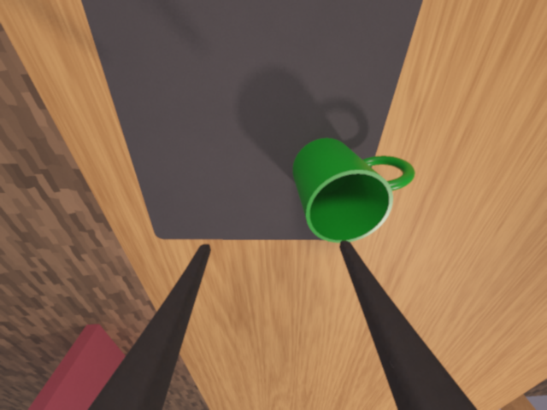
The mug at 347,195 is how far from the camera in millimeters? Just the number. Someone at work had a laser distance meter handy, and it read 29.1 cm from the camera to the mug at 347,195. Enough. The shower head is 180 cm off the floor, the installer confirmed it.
291
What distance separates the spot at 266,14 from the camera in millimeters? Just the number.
214
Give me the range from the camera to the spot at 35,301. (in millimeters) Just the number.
1934
